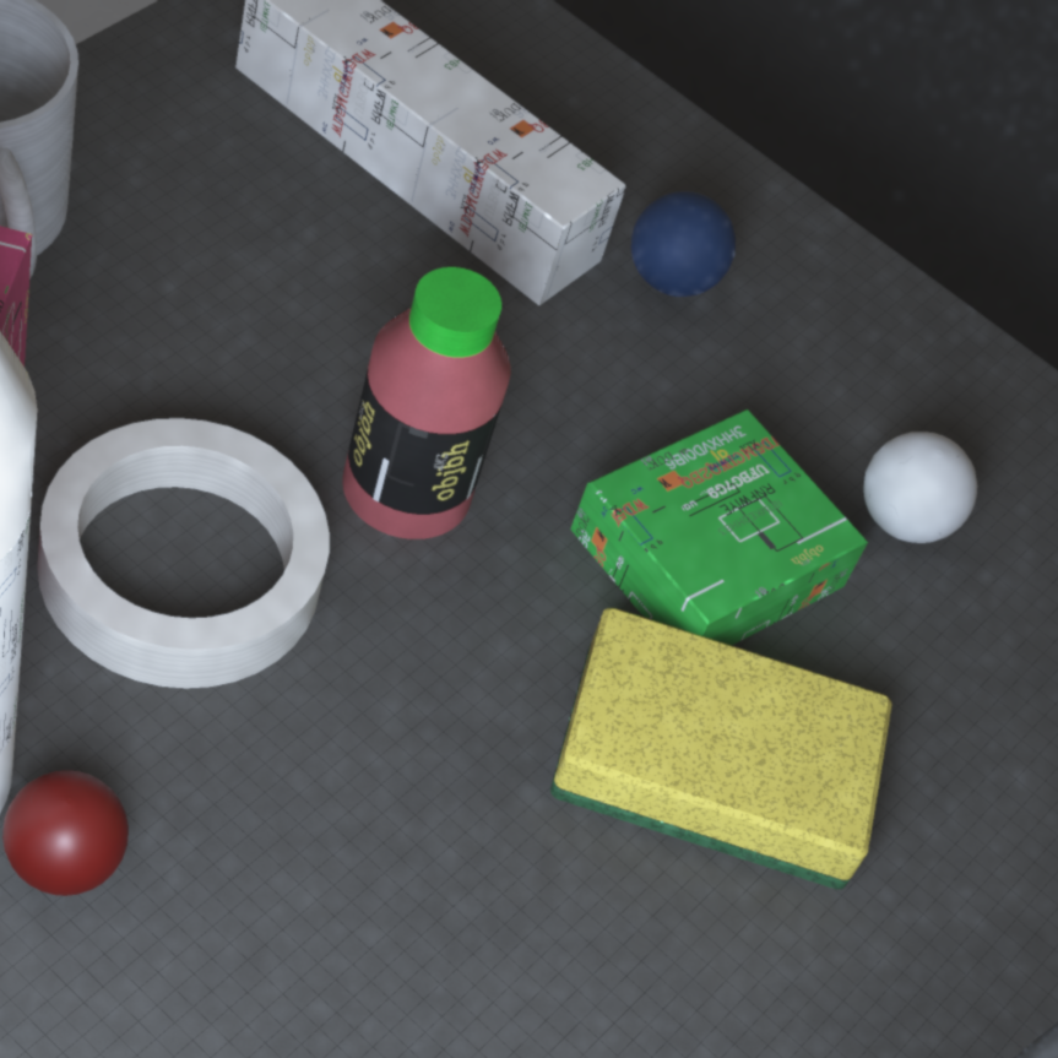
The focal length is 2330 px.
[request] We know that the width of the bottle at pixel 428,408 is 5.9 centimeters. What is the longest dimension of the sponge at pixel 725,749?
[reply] 13.3 centimeters
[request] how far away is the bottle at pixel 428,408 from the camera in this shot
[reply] 99.5 centimeters
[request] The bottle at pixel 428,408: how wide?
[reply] 5.9 centimeters
